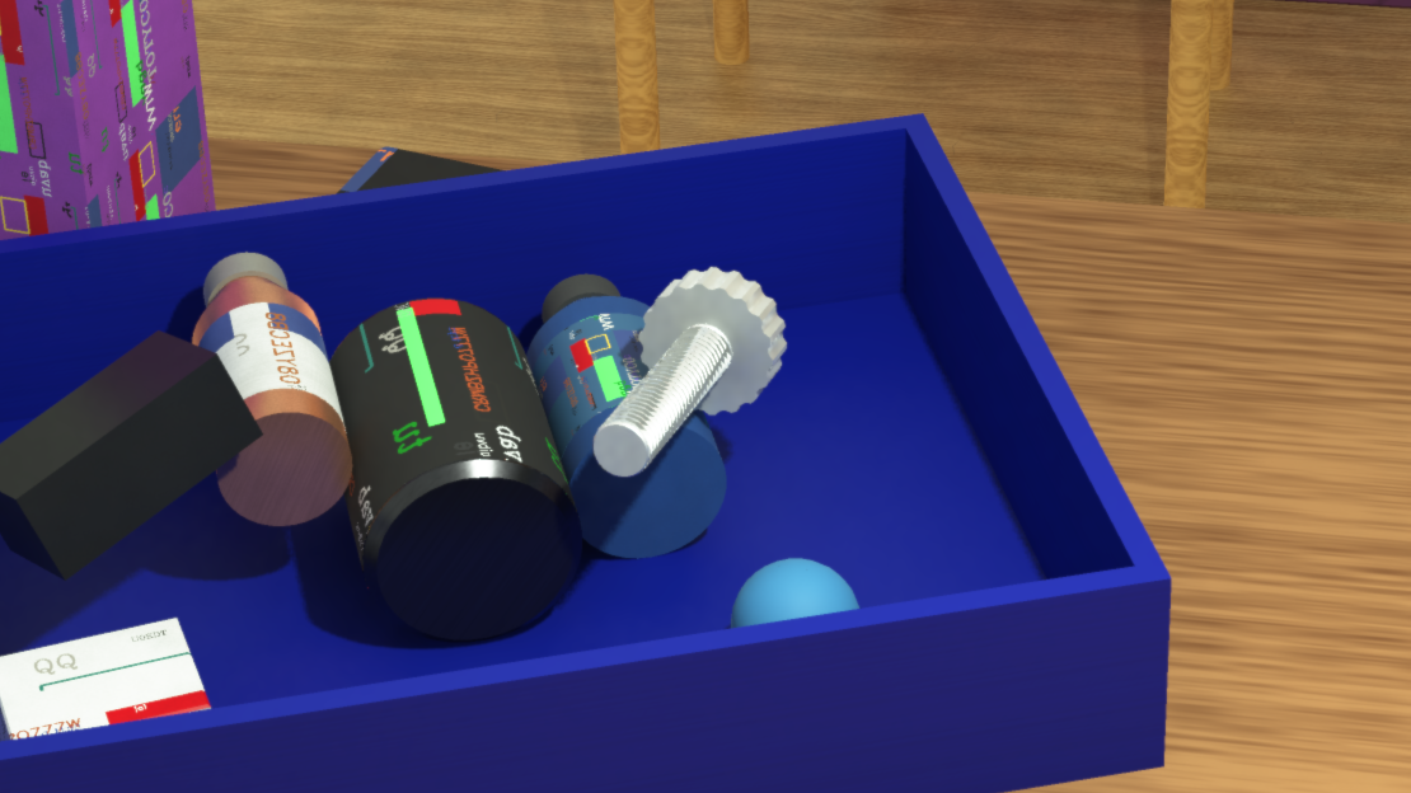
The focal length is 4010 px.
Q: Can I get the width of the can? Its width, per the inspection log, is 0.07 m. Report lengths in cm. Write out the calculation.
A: Actual size ≈ 7.0 cm (given)
So the width is 7.0 cm.
